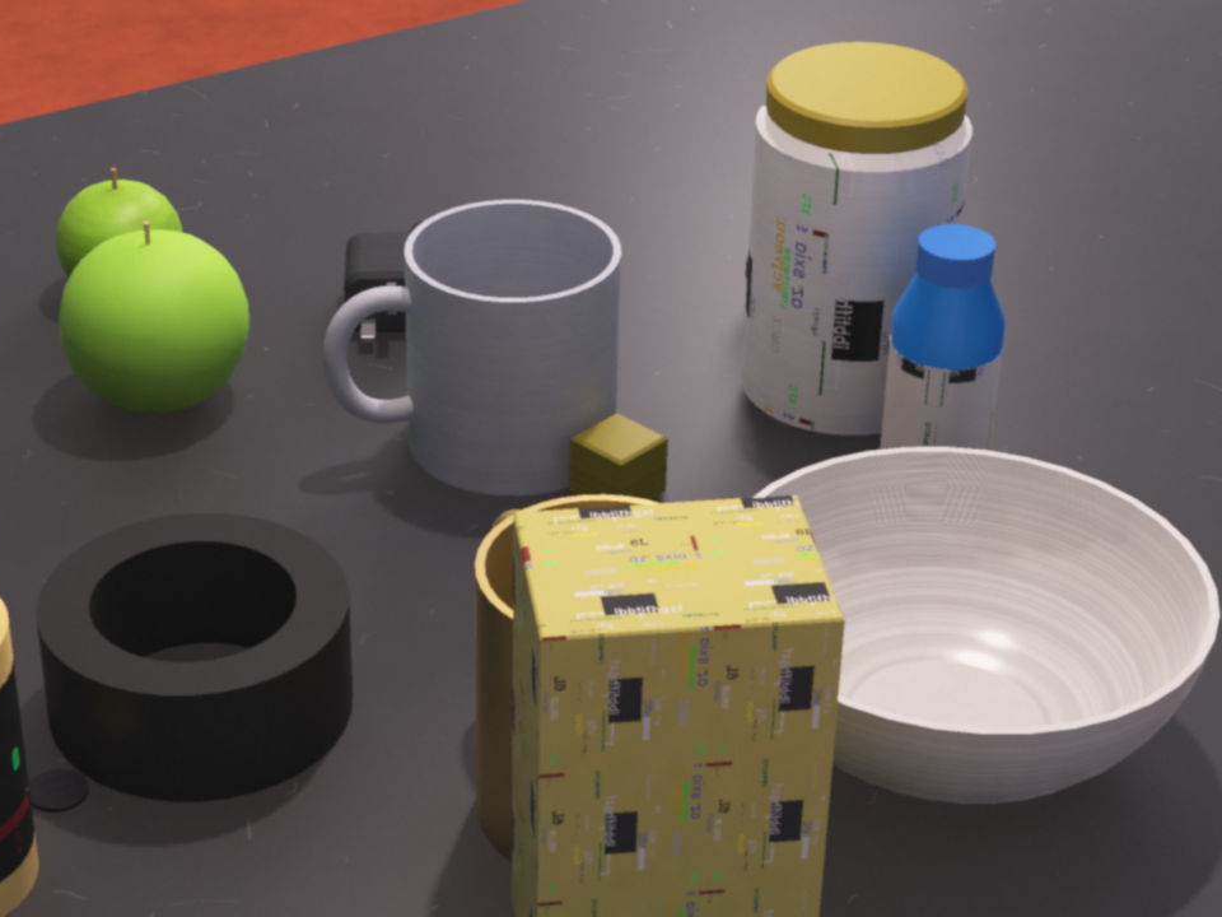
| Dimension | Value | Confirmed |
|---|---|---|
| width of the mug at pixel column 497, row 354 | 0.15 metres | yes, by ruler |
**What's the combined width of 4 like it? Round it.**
0.6 metres.

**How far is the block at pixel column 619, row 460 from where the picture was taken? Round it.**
1.32 metres.

